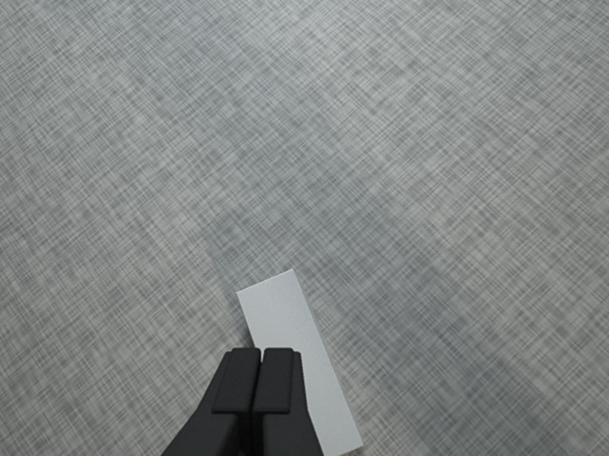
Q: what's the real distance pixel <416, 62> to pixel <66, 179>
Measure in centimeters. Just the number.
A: 25
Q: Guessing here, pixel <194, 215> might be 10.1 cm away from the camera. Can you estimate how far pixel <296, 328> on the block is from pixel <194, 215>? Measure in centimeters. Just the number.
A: 10.2
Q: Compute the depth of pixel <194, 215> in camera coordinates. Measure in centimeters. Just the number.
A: 26.3
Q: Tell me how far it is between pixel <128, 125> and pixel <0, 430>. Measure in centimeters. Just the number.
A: 20.5
